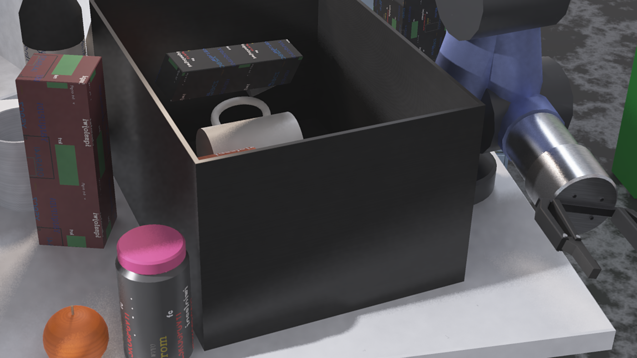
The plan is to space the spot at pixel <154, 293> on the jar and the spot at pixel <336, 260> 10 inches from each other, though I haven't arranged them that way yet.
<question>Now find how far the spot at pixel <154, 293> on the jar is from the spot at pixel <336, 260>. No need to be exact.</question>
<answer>8 inches</answer>
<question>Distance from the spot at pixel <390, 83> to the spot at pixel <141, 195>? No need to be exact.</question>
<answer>12 inches</answer>
